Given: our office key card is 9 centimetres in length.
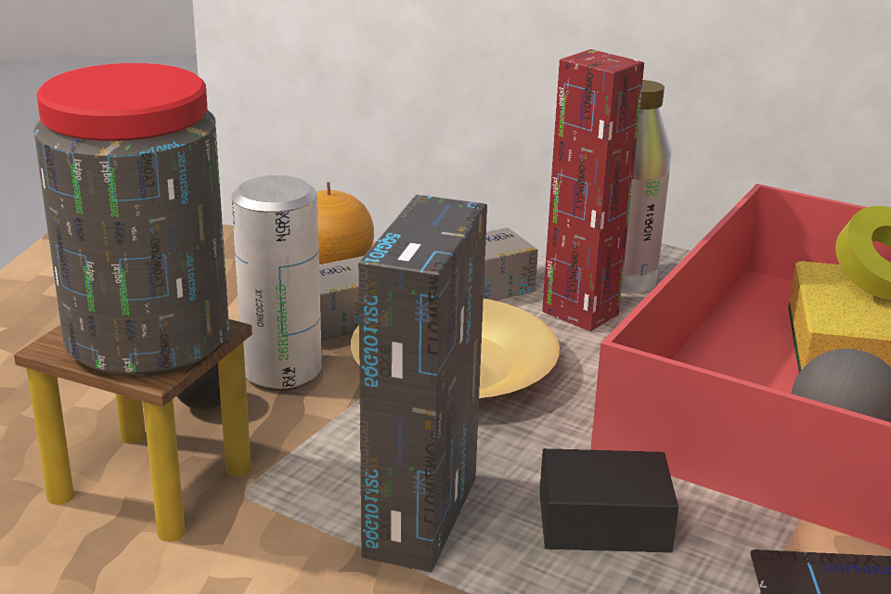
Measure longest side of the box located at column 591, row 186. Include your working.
Distance from the camera ≈ 85.0 cm
Opposite edges: (575, 324), (602, 52)
Size in the image = √((602 − 575)² + (324 − 52)²) = 273 px
Focal length ≈ 1210 px
True size = distance from the camera × size in the image ÷ focal length = 85.0 × 273 ÷ 1210 = 19.2 cm
